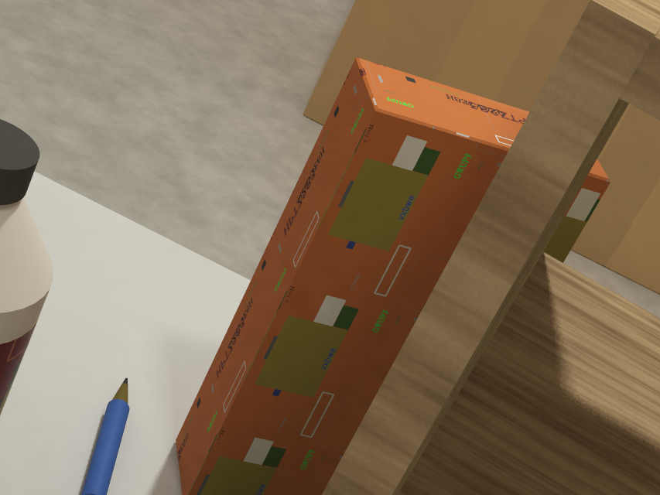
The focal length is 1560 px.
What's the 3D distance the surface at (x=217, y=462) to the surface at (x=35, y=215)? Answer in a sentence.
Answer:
In the real scene, the surface at (x=217, y=462) and the surface at (x=35, y=215) are separated by 18.4 centimetres, point to point.
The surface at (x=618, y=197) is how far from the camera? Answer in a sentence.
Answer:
In camera coordinates, the surface at (x=618, y=197) has a depth of 260.8 centimetres.
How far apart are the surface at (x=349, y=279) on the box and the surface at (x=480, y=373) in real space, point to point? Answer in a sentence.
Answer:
The surface at (x=349, y=279) on the box and the surface at (x=480, y=373) are 11.1 centimetres apart.
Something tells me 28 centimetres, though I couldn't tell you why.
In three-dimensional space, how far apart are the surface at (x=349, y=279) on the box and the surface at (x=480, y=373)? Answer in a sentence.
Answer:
As the crow flies, the surface at (x=349, y=279) on the box to the surface at (x=480, y=373) is 11.1 centimetres.
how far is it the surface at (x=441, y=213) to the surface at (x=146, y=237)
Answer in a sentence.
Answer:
A straight line from the surface at (x=441, y=213) to the surface at (x=146, y=237) would be 23.5 centimetres long.
